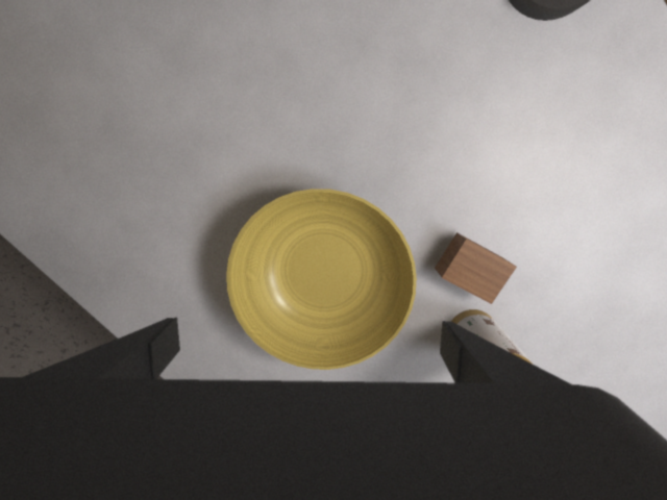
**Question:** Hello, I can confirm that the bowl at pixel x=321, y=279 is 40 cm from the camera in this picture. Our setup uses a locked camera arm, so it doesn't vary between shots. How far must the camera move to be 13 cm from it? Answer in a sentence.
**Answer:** That comes to 27 cm.

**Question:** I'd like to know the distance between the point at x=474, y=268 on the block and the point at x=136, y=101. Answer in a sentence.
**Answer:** The point at x=474, y=268 on the block and the point at x=136, y=101 are 35.6 cm apart.

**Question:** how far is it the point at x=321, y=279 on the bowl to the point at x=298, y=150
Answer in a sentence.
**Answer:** The segment joining the point at x=321, y=279 on the bowl and the point at x=298, y=150 has a length of 13.1 cm.

